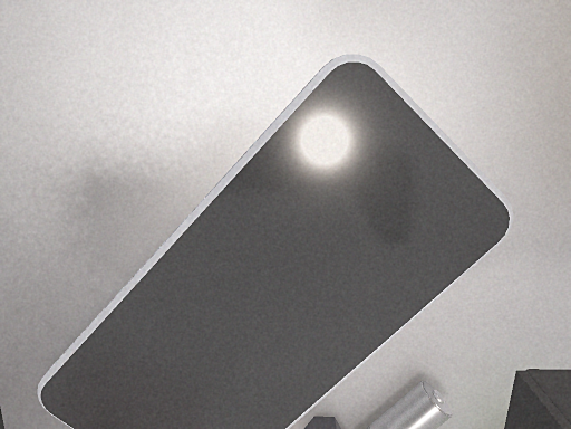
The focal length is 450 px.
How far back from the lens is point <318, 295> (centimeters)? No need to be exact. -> 14
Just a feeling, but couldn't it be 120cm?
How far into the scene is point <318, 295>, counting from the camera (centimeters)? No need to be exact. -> 14
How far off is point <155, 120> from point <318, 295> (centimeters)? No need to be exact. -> 7
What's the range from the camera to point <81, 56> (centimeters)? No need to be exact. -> 13
